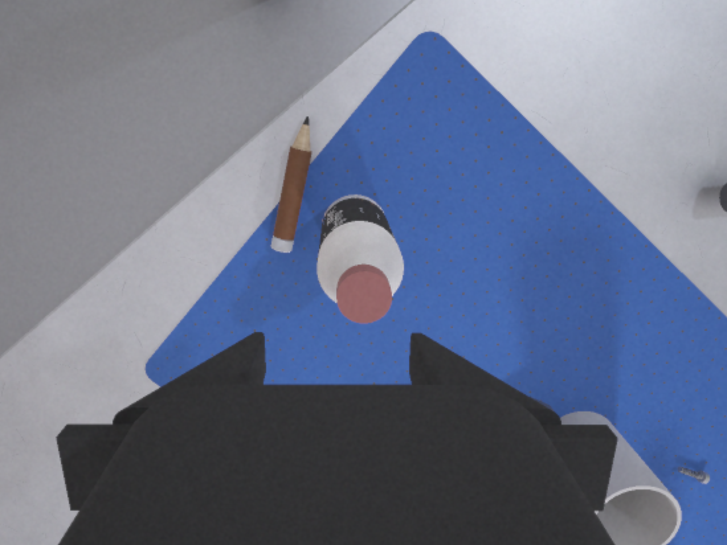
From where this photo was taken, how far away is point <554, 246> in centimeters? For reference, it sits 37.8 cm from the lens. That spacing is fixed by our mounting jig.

37.8 cm

